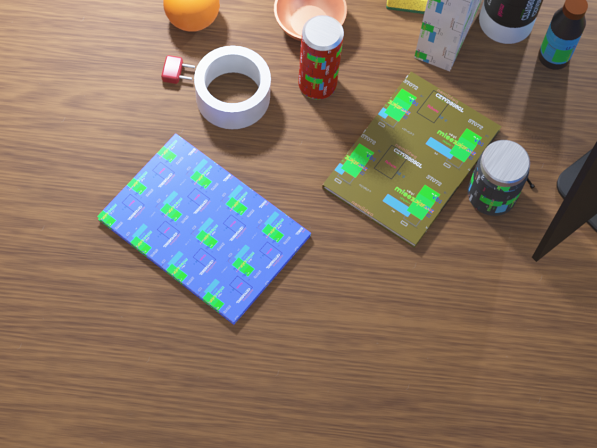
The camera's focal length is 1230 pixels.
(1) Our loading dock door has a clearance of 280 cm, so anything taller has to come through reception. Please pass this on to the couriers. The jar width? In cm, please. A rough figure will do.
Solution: 6
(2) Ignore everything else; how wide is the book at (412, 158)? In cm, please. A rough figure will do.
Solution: 15
